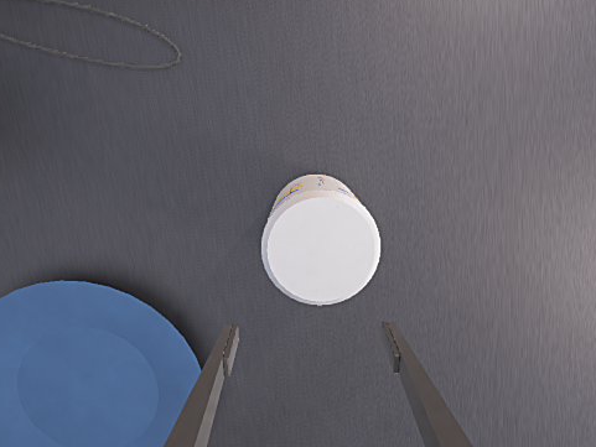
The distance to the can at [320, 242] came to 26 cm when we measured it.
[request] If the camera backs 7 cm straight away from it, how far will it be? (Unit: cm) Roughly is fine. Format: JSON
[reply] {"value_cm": 33}
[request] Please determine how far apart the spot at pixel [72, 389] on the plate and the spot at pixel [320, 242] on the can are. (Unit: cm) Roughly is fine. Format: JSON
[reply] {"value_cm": 30}
